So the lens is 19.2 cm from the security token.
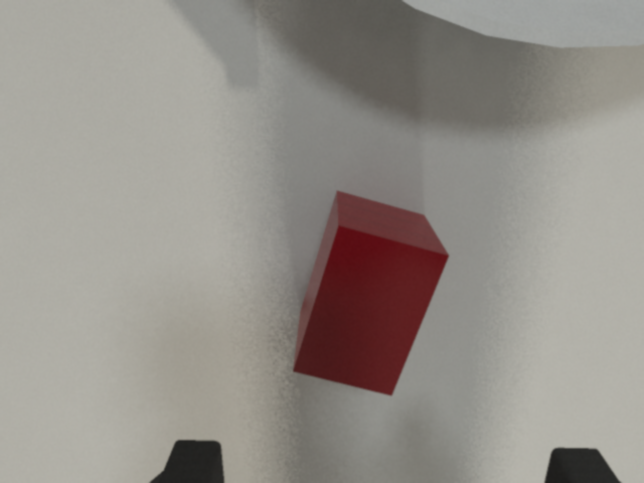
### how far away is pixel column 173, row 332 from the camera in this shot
approx. 17.6 cm

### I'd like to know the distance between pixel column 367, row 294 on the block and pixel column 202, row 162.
approx. 6.9 cm

